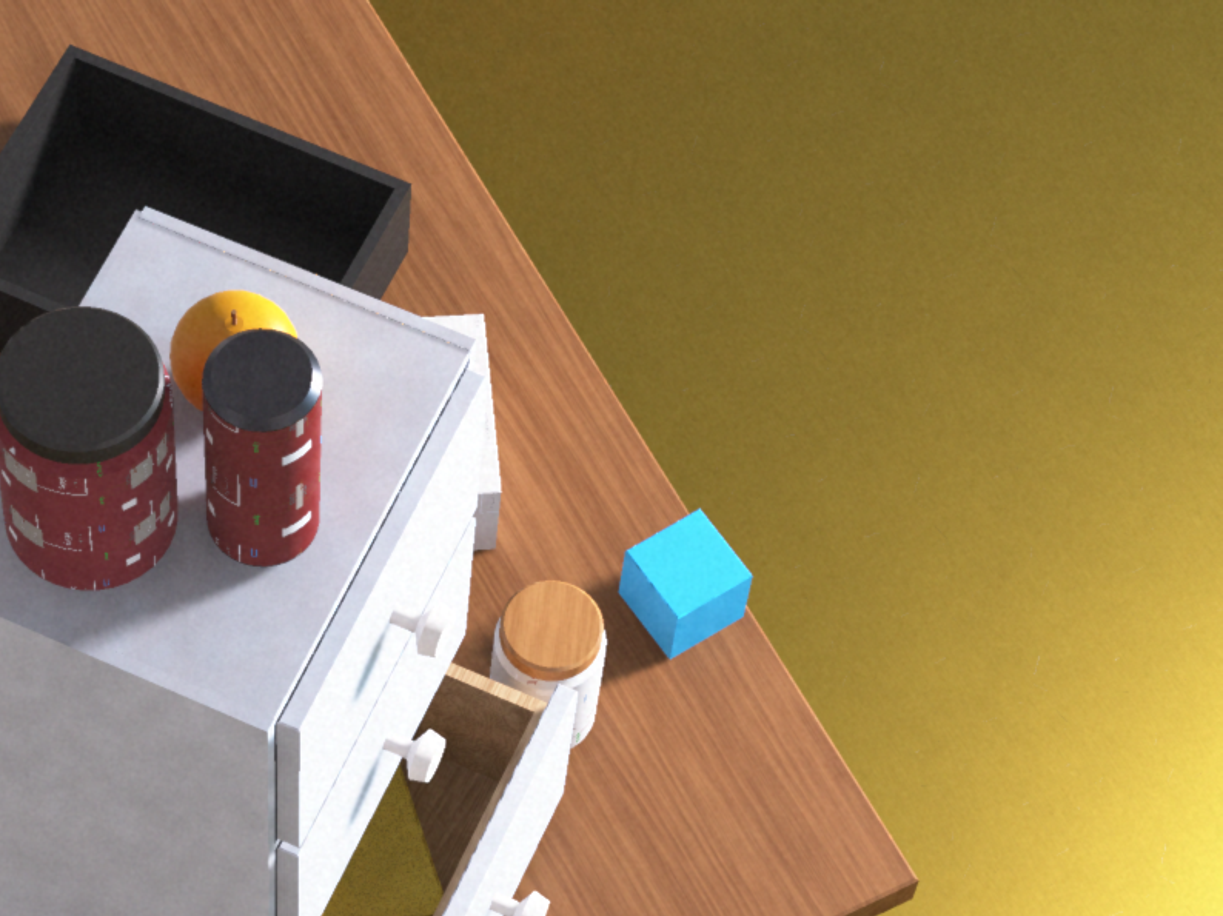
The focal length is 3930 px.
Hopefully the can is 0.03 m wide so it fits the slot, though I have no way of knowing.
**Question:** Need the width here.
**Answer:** 0.05 m

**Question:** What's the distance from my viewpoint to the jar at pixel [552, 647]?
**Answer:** 2.18 m

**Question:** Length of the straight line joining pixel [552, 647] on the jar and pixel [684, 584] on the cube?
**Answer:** 0.12 m

